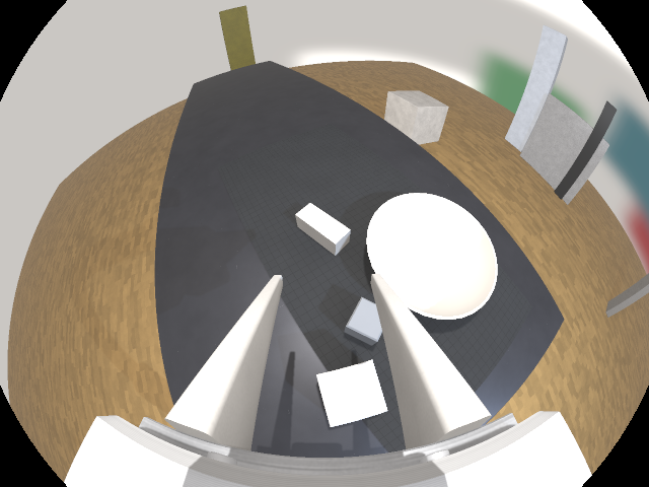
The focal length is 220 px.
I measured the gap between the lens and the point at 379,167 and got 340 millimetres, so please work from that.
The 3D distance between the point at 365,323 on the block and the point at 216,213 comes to 258 millimetres.
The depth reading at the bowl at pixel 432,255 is 244 millimetres.
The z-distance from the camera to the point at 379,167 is 340 millimetres.
